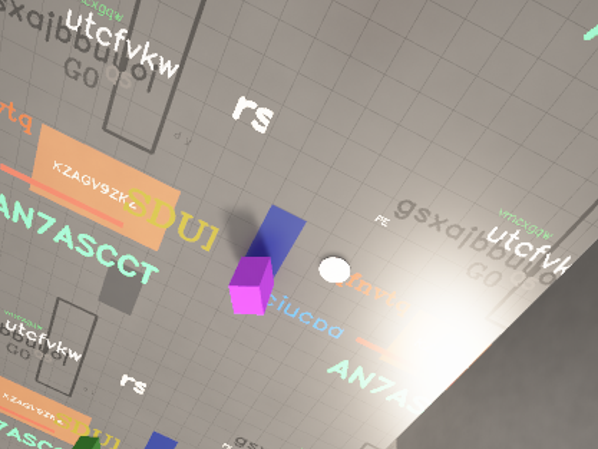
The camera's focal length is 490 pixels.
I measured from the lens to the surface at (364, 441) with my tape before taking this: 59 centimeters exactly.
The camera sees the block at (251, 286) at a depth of 44 centimeters.
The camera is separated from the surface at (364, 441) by 59 centimeters.
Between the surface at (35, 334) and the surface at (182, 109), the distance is 36 centimeters.
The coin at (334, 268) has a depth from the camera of 46 centimeters.
